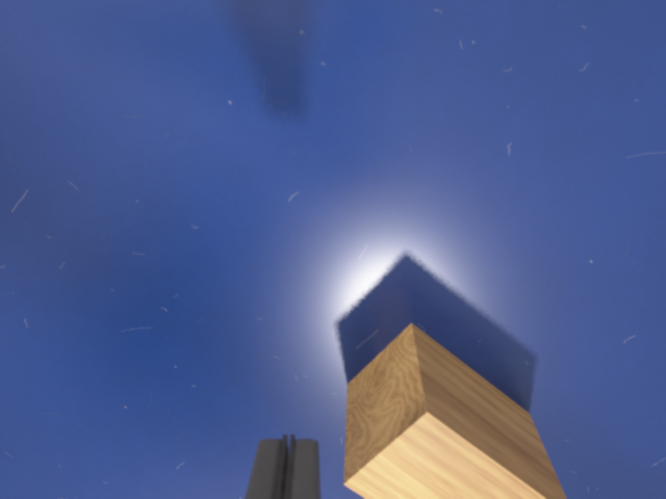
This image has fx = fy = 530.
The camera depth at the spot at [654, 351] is 0.226 m.
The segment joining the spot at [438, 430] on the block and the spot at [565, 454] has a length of 0.111 m.
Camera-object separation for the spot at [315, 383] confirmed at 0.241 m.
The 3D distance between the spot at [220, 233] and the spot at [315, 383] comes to 0.082 m.
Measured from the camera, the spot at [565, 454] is 0.25 m away.
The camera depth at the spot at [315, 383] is 0.241 m.
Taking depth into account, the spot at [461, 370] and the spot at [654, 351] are 0.084 m apart.
